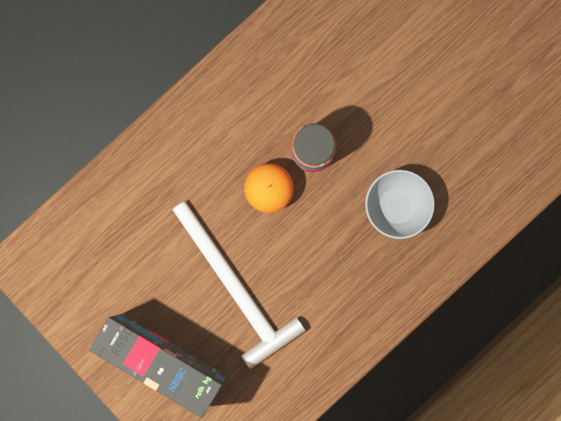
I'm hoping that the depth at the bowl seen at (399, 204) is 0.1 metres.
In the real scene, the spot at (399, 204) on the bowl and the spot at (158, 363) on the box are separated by 0.49 metres, point to point.
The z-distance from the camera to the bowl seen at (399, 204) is 2.16 metres.
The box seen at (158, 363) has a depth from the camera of 1.98 metres.
